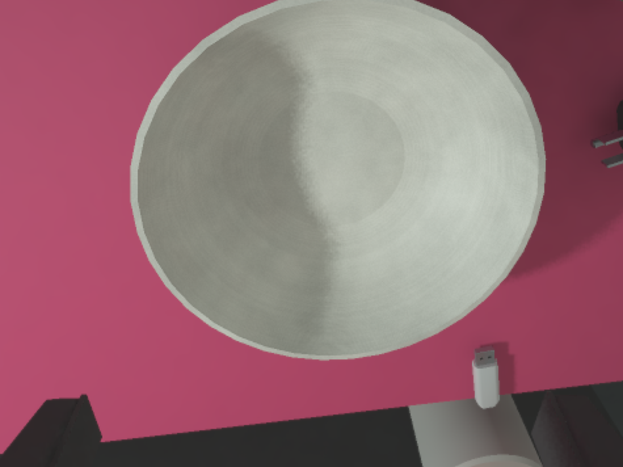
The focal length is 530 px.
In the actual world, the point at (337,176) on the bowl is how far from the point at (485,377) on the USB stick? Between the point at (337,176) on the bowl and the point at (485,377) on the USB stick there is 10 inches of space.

10 inches

